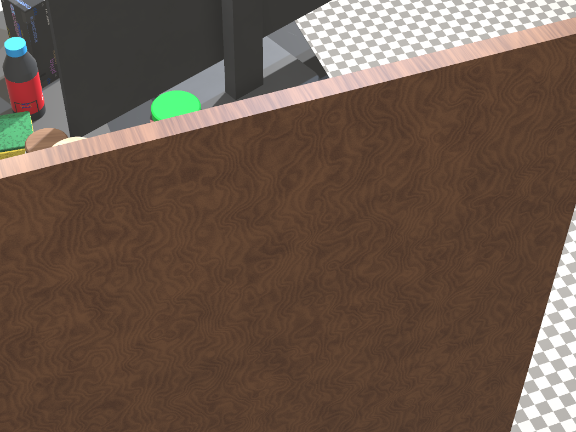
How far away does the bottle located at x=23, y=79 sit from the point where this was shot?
1658 millimetres
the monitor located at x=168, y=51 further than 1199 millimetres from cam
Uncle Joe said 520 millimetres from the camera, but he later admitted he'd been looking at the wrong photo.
yes
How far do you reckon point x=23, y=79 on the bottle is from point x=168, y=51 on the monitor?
222 millimetres
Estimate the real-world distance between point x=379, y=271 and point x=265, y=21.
697 millimetres
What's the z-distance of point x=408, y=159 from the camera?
1026 millimetres
